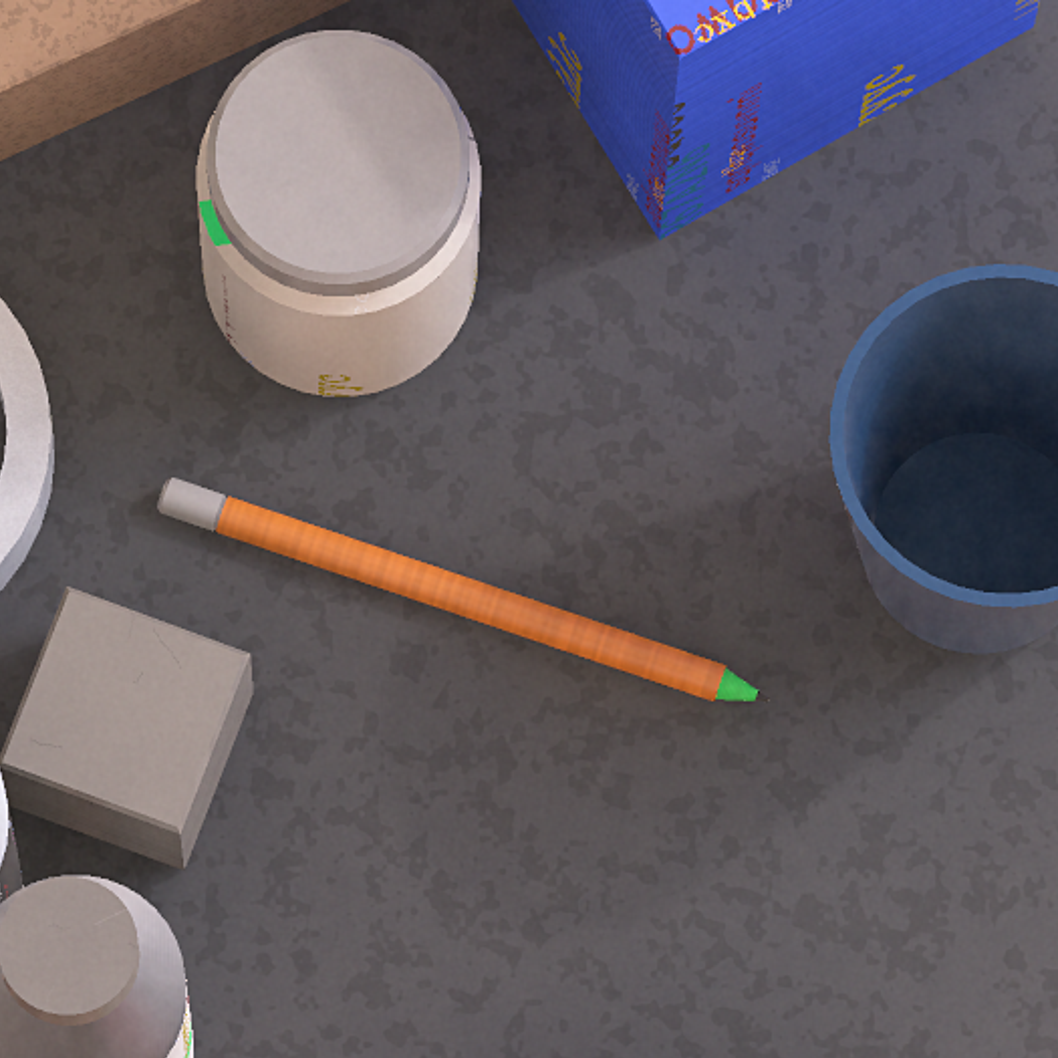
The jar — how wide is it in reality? 0.06 m
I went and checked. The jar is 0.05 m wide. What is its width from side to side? 0.05 m
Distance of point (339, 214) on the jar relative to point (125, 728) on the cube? 0.1 m
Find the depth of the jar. 1.68 m
